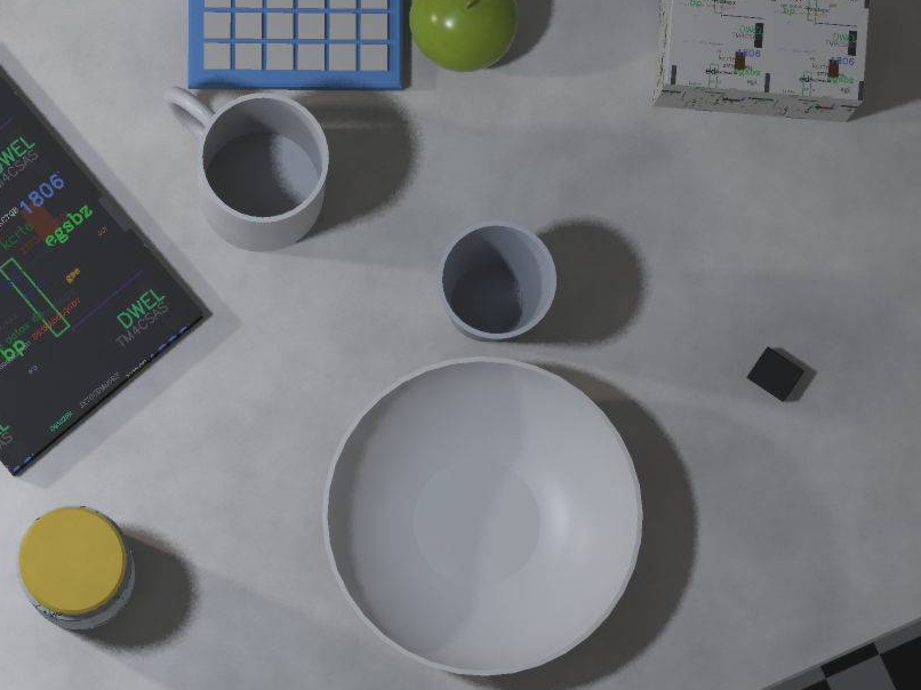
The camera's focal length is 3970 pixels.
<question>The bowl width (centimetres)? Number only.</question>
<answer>19</answer>
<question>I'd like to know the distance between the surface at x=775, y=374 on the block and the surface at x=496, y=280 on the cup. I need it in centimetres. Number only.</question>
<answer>18</answer>
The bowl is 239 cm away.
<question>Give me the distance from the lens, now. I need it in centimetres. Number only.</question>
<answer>239</answer>
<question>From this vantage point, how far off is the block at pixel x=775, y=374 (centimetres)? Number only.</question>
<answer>239</answer>
